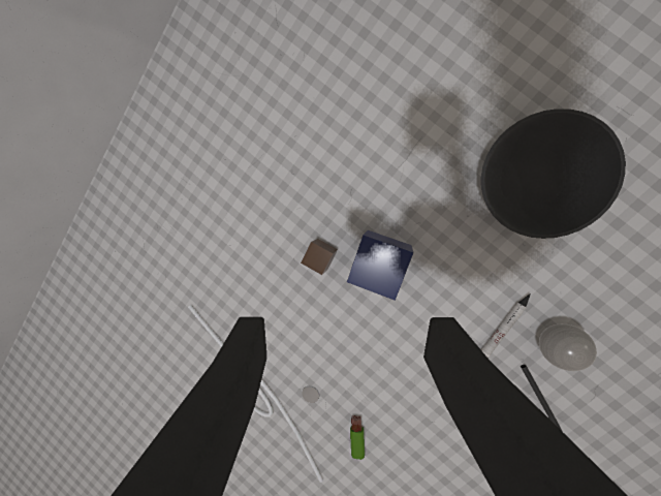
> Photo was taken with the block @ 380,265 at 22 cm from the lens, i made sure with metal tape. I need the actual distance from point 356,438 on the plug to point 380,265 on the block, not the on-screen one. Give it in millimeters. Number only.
180
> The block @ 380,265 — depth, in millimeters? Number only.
220
